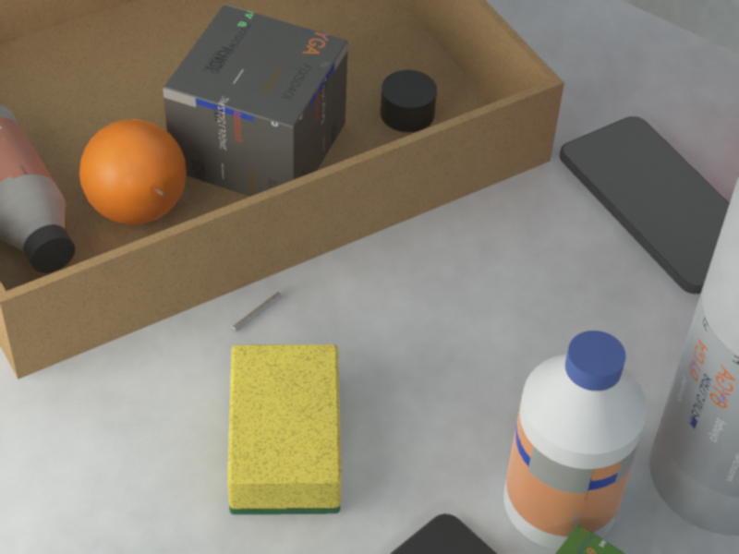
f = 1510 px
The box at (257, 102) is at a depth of 98.4 centimetres.
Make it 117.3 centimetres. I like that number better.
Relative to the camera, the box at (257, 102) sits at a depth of 98.4 centimetres.
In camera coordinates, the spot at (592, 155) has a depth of 106.8 centimetres.
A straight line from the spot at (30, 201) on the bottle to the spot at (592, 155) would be 38.9 centimetres long.
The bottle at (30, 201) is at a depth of 96.5 centimetres.
